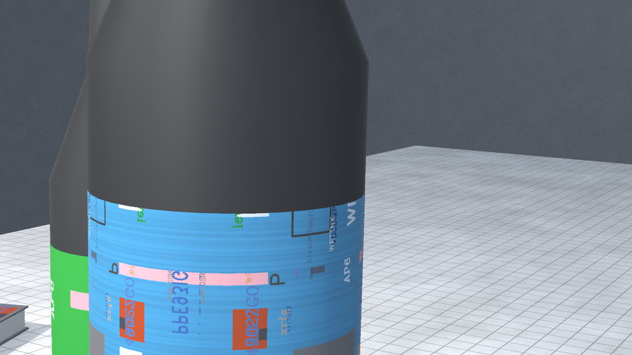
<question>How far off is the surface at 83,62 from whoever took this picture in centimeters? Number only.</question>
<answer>411.3</answer>
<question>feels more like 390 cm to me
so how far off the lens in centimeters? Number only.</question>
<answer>411.3</answer>
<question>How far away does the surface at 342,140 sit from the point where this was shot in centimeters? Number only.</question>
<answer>26.3</answer>
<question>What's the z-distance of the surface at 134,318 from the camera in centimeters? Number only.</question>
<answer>26</answer>
